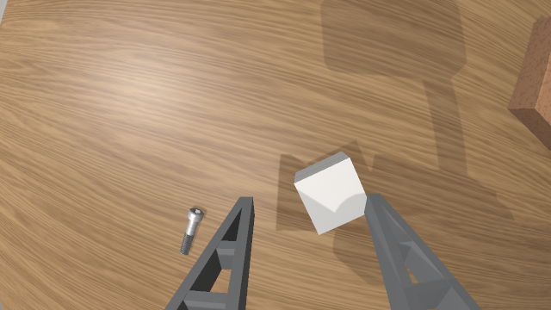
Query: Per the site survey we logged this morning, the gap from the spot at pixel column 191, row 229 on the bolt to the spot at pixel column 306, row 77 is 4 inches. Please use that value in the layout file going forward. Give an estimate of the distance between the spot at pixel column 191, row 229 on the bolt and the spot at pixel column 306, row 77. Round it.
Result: 4 inches.
